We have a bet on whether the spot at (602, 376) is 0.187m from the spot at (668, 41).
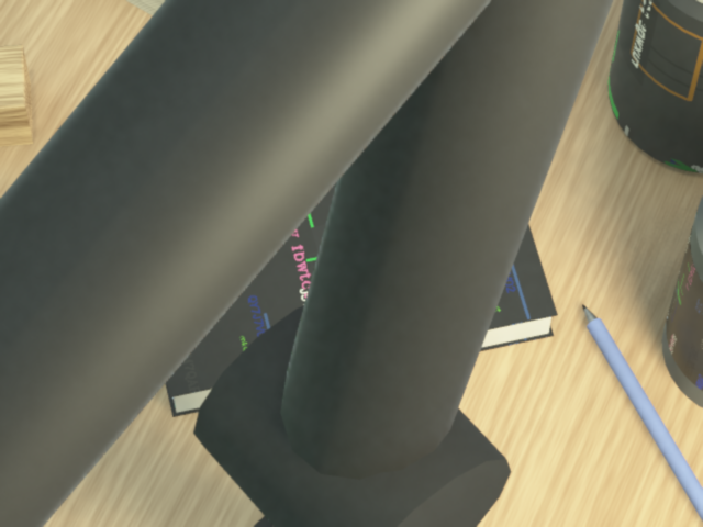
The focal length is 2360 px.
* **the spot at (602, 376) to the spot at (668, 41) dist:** 0.149m
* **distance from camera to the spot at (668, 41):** 1.002m
